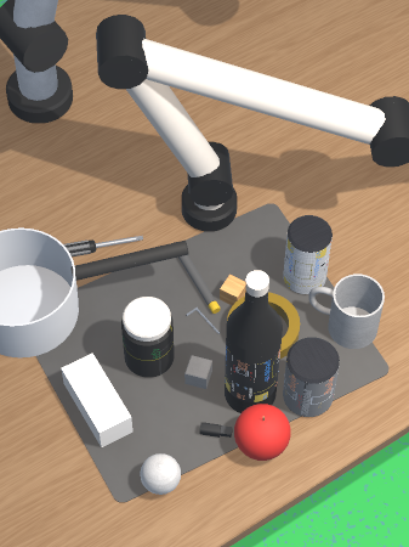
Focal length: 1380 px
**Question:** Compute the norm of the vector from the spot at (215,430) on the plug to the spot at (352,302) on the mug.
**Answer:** about 0.3 metres

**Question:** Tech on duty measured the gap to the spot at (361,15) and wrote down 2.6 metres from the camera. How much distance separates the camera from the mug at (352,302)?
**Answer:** about 2.23 metres

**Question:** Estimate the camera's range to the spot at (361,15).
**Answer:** 2.6 metres

